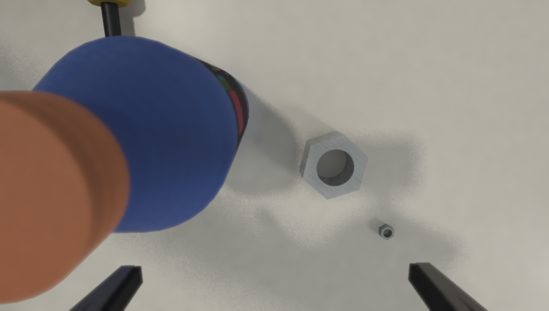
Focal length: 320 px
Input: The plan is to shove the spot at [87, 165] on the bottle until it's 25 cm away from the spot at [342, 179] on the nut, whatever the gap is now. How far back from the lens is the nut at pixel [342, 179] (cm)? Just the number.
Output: 22
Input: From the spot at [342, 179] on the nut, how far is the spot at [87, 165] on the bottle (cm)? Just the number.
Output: 19
